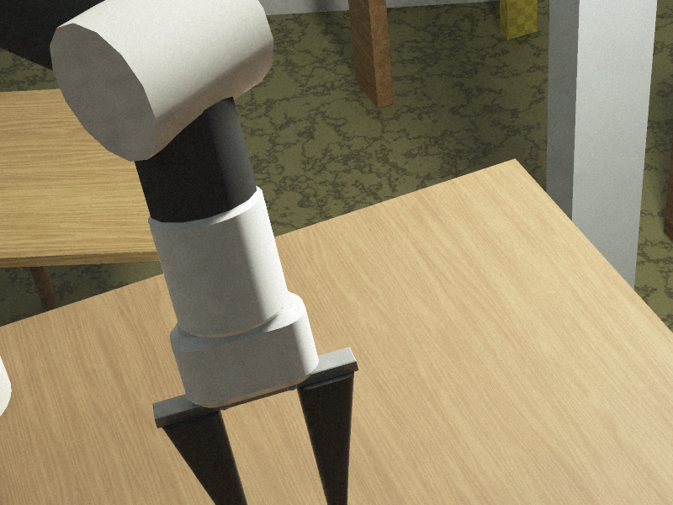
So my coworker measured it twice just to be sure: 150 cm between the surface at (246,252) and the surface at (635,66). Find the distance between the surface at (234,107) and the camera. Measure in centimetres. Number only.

65

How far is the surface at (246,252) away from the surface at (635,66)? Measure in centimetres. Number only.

150

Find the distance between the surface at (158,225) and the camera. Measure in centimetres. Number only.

65.9

